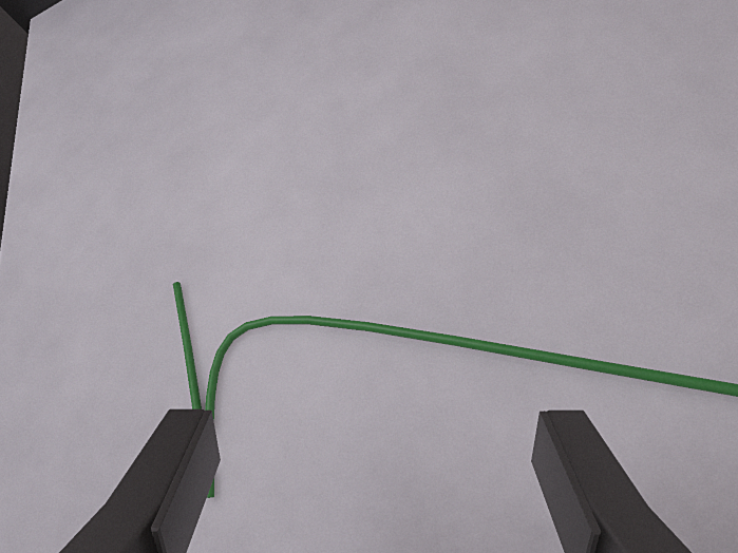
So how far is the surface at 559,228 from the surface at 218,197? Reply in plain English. From the surface at 559,228 to the surface at 218,197 it is 16.4 cm.
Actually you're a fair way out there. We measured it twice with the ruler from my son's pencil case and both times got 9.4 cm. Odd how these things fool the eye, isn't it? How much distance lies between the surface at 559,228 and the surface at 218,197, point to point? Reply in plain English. Measured in 3D, the distance from the surface at 559,228 to the surface at 218,197 is 9.4 cm.
